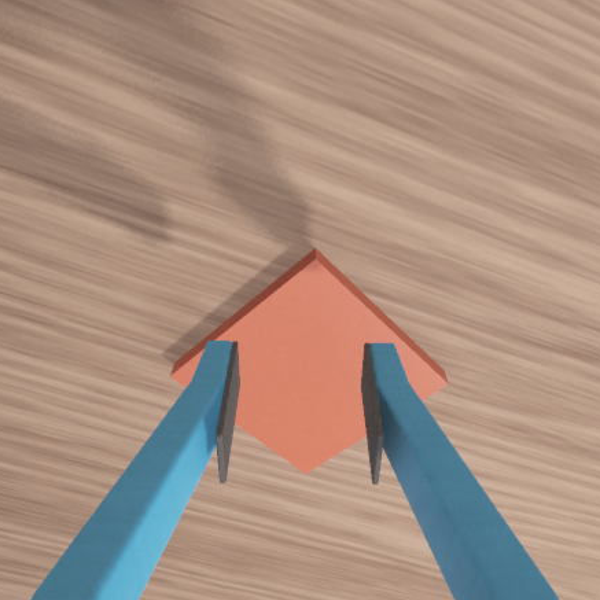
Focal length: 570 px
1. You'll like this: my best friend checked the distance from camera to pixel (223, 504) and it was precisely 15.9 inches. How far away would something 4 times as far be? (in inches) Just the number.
63.6
